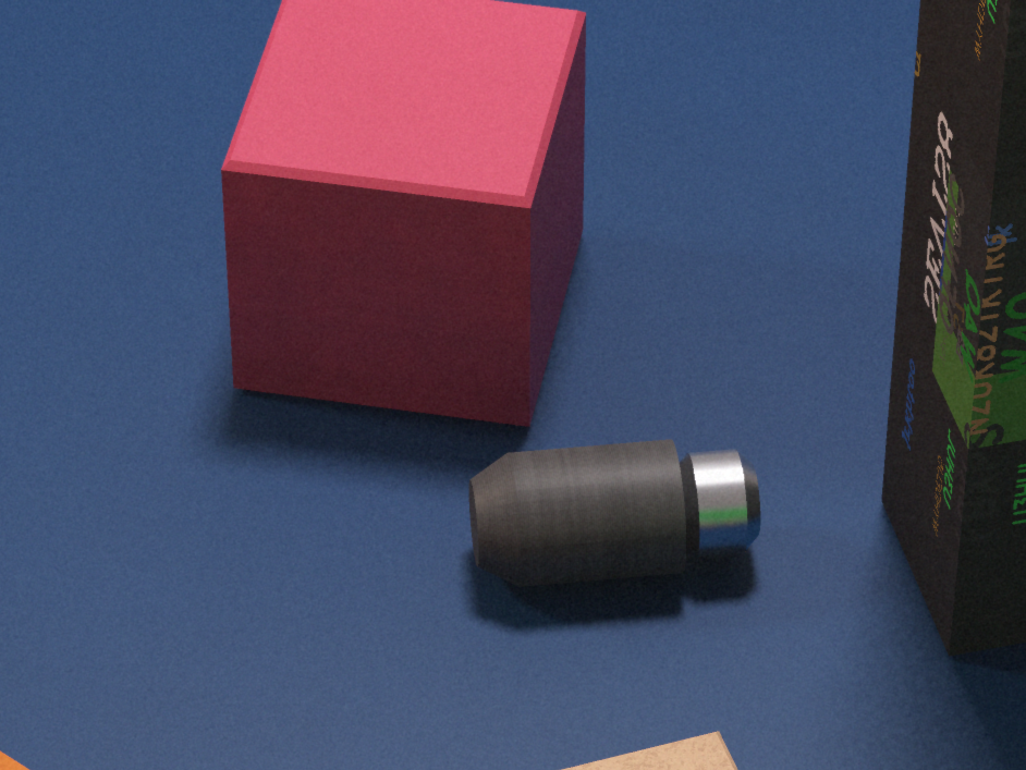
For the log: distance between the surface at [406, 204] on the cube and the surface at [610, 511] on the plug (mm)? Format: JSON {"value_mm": 66}
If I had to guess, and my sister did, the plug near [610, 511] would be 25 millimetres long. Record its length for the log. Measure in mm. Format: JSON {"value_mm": 51}
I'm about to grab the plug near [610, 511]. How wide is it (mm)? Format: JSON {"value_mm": 23}
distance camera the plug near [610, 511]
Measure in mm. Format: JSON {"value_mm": 810}
